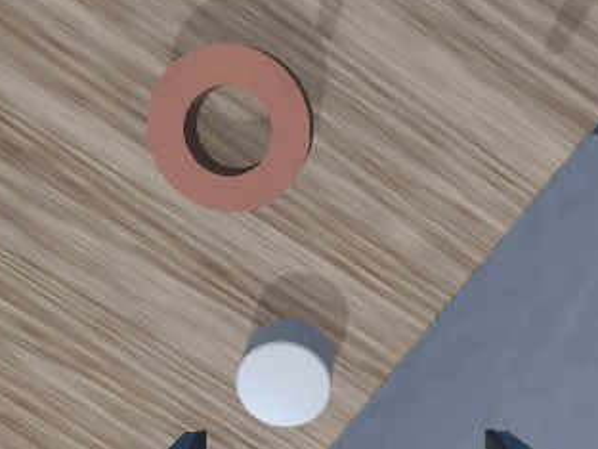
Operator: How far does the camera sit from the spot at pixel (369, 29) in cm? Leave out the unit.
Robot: 21.4
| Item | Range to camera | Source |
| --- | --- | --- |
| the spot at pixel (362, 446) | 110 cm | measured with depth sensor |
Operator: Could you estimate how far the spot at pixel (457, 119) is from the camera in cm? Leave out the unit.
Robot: 23.2
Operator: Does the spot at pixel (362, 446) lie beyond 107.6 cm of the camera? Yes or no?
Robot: yes
